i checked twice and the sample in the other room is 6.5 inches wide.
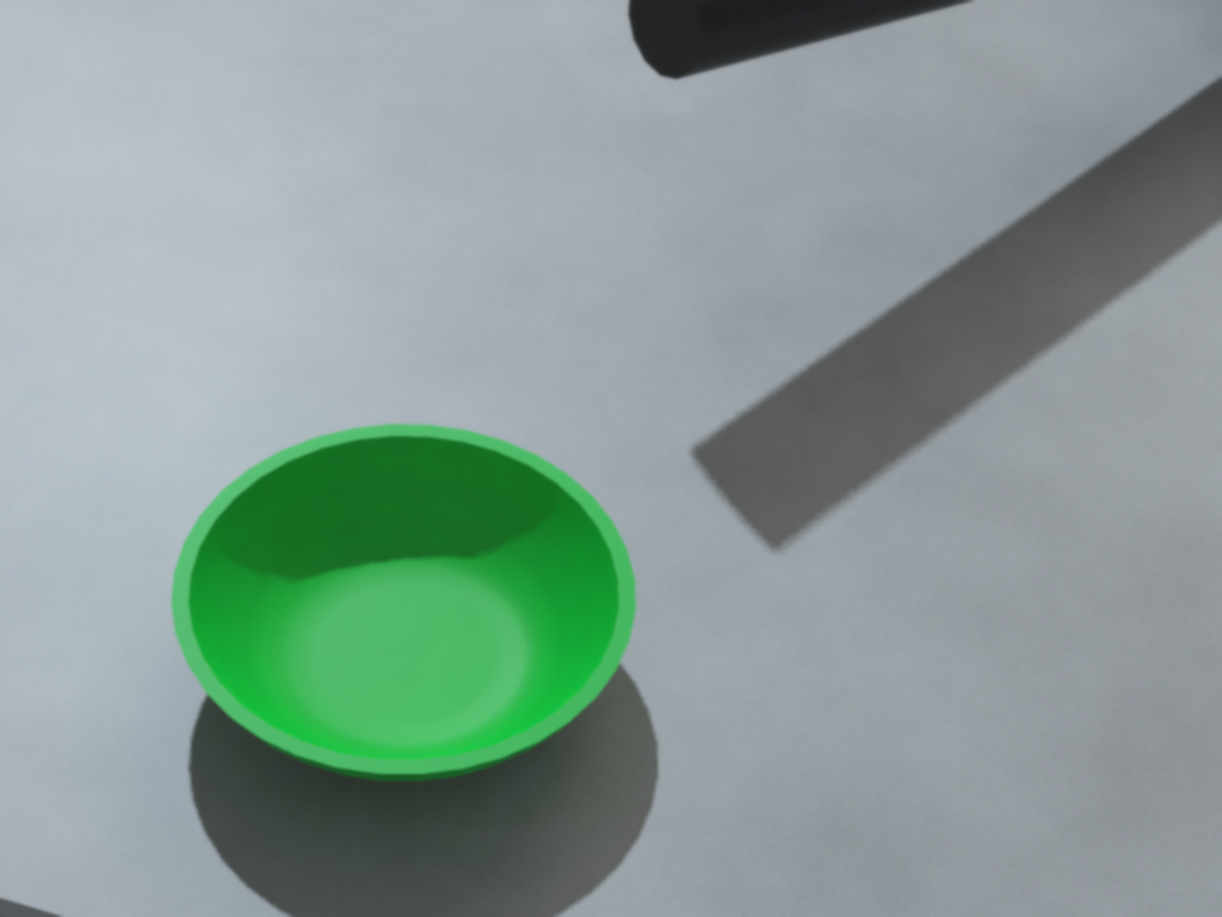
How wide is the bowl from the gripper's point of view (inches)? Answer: 3.2 inches
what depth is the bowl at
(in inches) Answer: 24.4 inches
